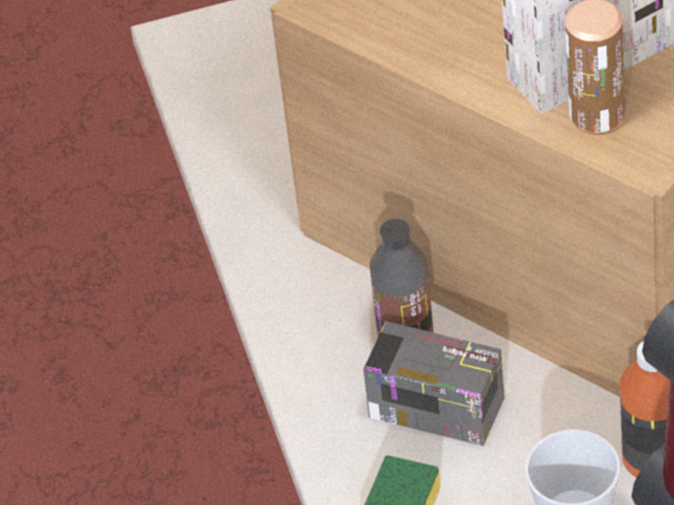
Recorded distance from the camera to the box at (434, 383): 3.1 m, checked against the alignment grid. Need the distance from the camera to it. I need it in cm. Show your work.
Depth ≈ 310.0 cm (as stated)
Answer: 310.0 cm
